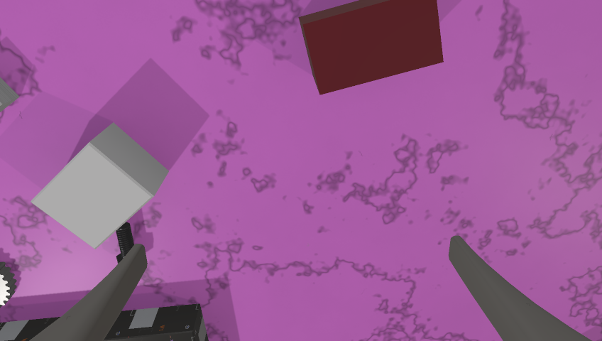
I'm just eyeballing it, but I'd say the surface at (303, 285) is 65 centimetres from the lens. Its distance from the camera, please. 32 centimetres
